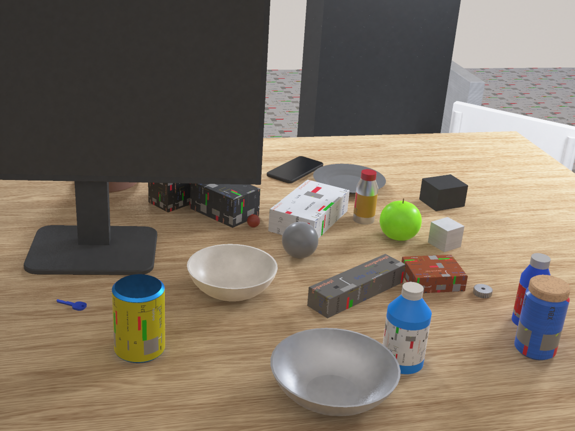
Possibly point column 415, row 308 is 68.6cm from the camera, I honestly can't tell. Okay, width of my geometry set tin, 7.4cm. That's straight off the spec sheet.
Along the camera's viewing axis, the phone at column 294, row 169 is 182.9cm out.
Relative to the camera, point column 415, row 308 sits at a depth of 114.4cm.
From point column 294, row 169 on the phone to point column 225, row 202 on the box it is 31.4cm.
